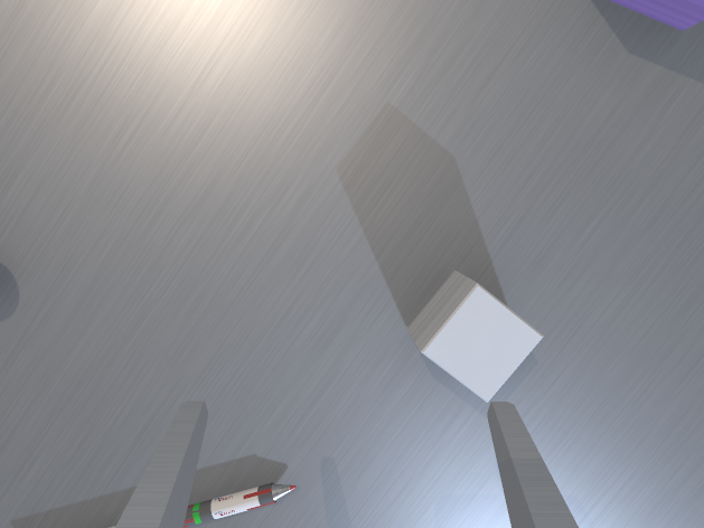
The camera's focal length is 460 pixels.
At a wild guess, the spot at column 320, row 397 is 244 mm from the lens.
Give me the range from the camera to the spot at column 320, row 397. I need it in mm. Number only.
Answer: 207
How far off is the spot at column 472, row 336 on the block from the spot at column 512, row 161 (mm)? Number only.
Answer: 78
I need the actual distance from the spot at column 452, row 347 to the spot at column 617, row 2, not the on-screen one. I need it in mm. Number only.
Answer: 156
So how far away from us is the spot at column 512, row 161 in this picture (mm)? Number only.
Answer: 196
